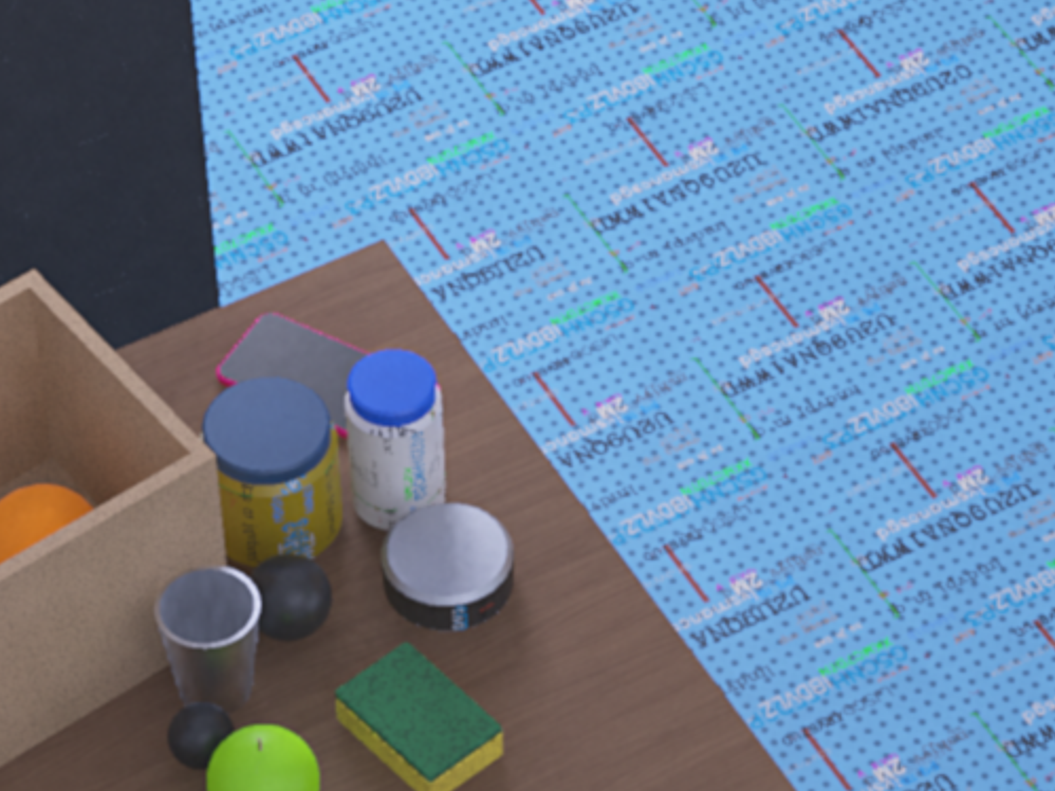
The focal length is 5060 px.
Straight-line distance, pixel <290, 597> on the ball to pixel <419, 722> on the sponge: 0.12 m.
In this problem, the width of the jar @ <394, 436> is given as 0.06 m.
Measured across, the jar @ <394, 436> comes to 0.06 m.
